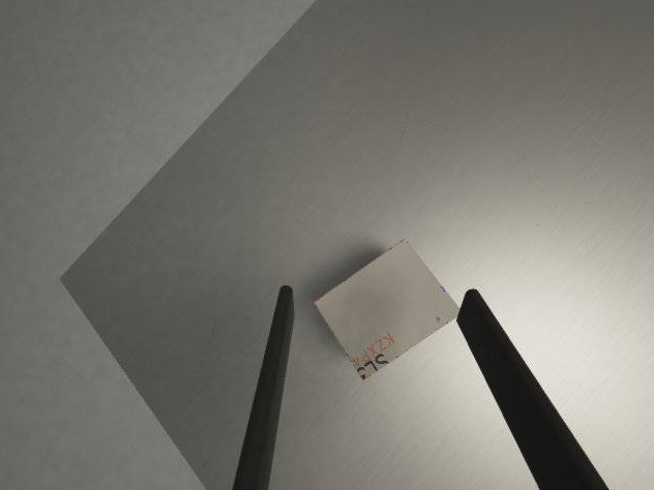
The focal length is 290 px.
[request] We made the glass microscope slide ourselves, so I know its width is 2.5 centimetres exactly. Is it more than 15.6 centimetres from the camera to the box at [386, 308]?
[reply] Yep.
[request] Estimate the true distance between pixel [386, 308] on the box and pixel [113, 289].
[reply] 32.6 centimetres.
